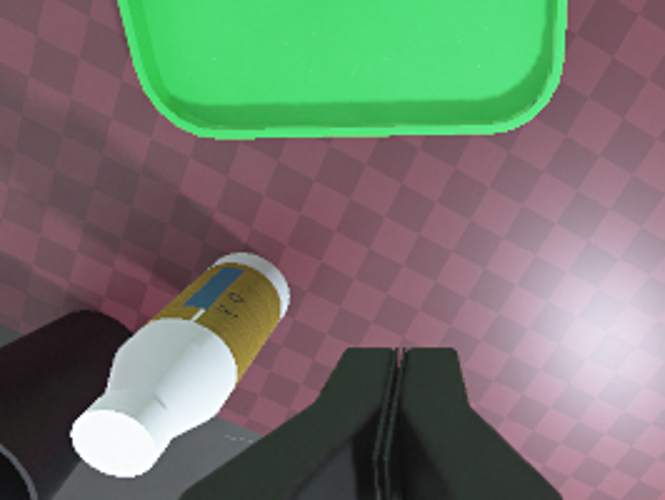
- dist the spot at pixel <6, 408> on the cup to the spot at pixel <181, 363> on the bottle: 9 centimetres
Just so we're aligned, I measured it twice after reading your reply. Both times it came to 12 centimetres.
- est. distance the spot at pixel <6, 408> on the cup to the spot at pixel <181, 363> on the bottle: 12 centimetres
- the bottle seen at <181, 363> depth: 33 centimetres
